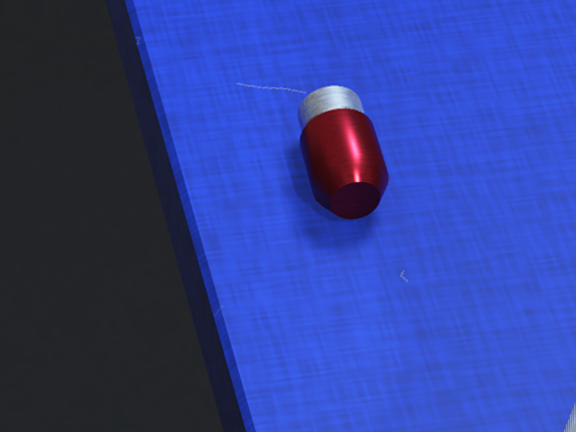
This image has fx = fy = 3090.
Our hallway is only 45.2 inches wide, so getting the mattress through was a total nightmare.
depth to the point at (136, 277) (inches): 78.6
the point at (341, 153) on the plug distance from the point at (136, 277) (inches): 46
